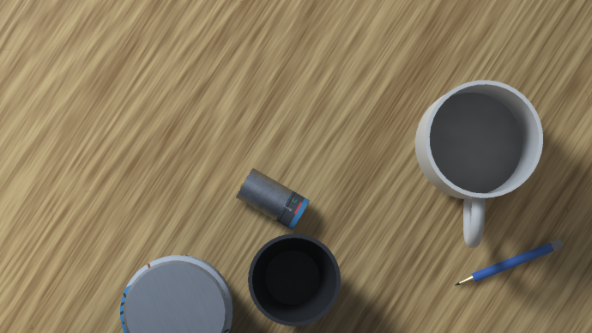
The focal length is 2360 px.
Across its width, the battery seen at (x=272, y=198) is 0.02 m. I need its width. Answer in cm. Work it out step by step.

Physical span ≈ 2.0 cm (your figure)
So the width is 2.0 cm.
